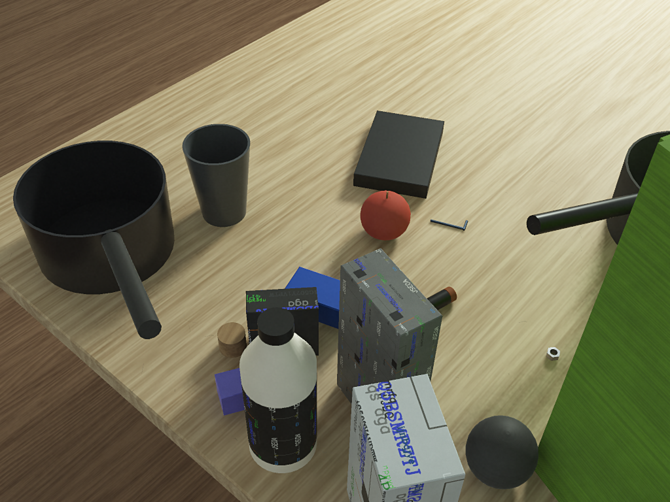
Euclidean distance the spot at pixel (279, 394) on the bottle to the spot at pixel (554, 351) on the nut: 0.347 metres
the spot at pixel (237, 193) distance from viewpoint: 0.933 metres
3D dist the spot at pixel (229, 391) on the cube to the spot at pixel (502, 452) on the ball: 0.268 metres
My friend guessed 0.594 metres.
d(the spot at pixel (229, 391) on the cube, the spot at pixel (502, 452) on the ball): 0.268 metres
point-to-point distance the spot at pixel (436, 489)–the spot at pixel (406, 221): 0.428 metres
